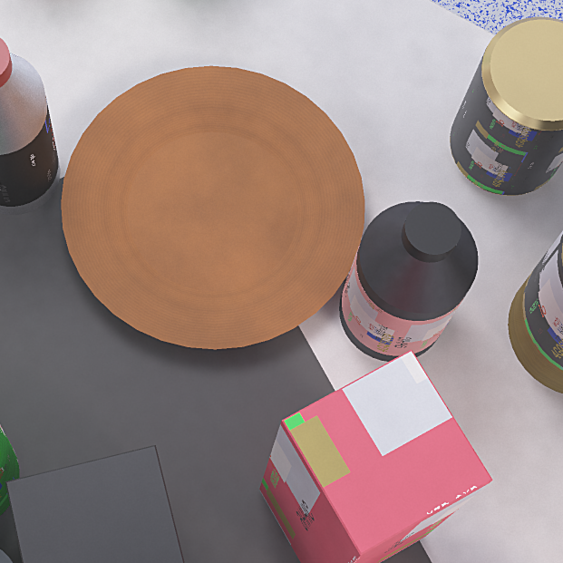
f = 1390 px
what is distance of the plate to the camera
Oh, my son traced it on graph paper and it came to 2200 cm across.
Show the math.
2200 cm can't be right, so I'll go by the picture.
True size ≈ 19.2 cm
Opposite edges: (62, 207), (364, 207)
Size in pixels = 364 - 62 = 302 px
Distance = focal length × true size / size in pixels = 1390 × 19.2 / 302 = 88.4 cm
